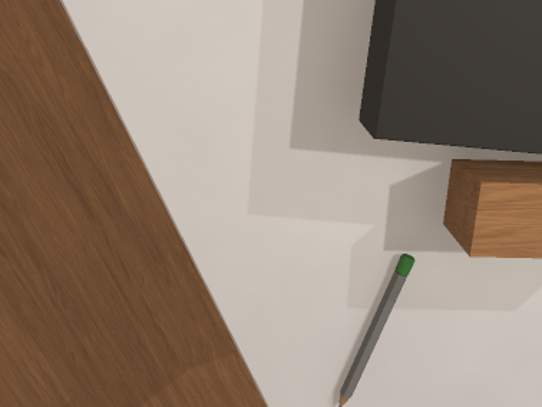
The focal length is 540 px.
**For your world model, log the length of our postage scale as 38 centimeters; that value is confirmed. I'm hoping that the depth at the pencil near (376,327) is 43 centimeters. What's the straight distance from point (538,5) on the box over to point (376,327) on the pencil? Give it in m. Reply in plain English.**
About 0.219 meters apart.

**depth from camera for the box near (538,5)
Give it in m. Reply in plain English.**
Approximately 0.255 meters.

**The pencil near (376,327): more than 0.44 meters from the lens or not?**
No.

